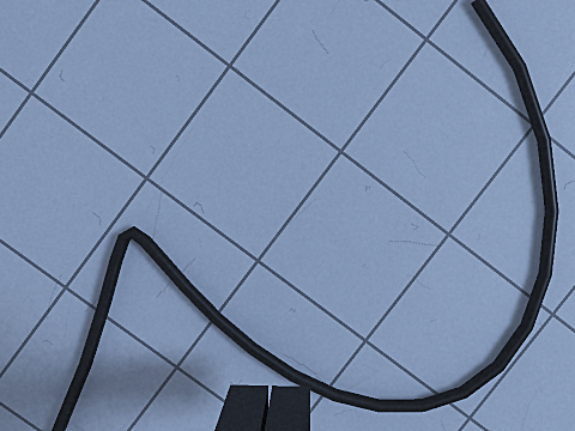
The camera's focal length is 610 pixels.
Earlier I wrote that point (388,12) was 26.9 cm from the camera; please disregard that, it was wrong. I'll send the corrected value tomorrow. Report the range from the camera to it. 17.8 cm
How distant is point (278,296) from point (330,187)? 3.6 cm
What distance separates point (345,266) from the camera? 18.4 cm
